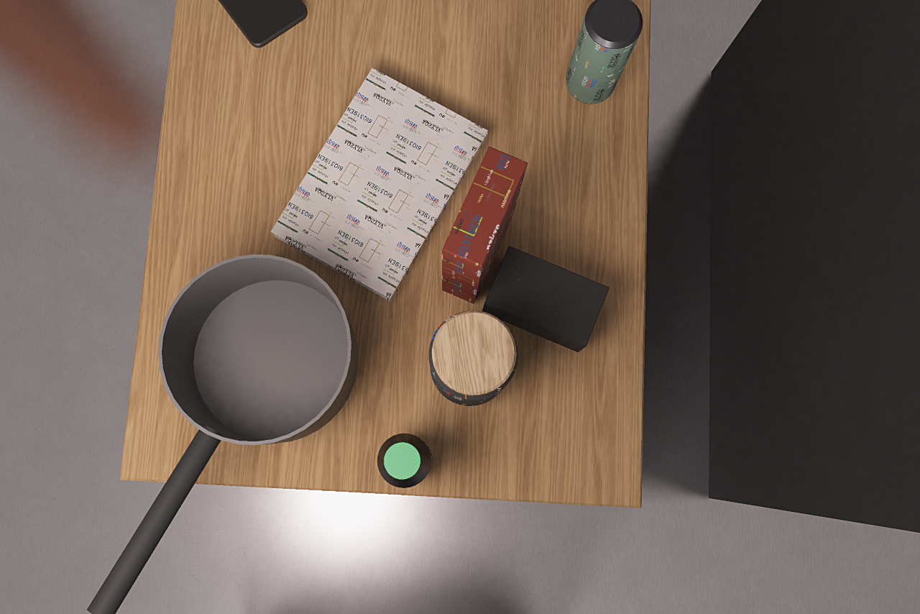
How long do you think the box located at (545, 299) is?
Around 0.104 meters
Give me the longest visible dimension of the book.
Around 0.202 meters
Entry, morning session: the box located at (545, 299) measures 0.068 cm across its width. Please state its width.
0.068 cm can't be right. It looks like about 0.068 meters.
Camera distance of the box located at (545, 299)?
Around 0.825 meters
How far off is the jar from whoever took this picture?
Around 0.739 meters
